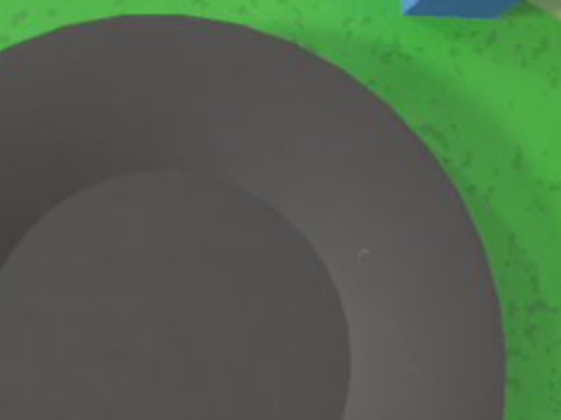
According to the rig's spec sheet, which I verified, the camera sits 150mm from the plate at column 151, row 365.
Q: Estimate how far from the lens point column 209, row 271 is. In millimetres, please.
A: 157mm
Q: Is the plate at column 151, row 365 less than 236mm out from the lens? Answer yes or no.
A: yes
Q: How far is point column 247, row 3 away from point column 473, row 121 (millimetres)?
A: 52mm
